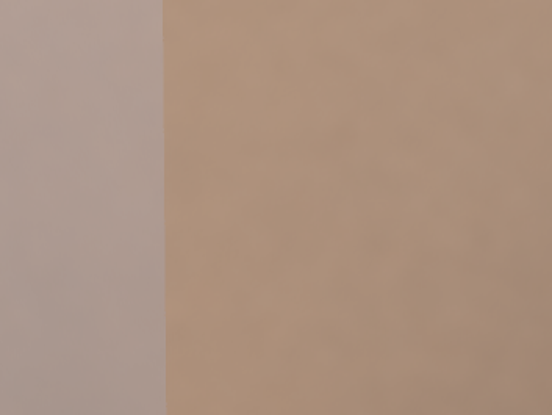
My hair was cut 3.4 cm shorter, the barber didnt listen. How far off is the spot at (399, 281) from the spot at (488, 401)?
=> 3.2 cm
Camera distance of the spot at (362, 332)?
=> 38.6 cm
